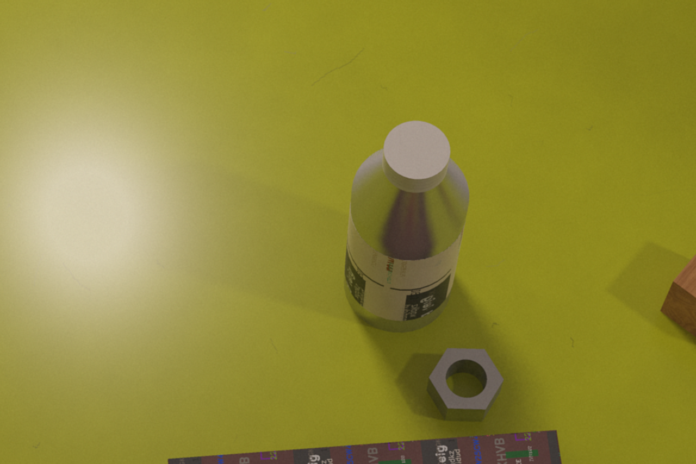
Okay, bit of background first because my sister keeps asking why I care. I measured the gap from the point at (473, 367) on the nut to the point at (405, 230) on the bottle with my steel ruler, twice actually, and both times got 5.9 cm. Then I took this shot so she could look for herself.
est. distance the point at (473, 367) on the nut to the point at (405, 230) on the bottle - 5.9 cm
